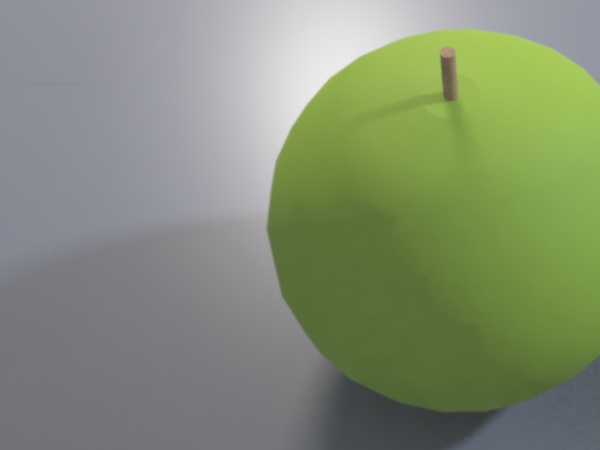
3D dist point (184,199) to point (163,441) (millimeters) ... 61
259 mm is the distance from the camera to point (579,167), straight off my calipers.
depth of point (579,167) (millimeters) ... 259
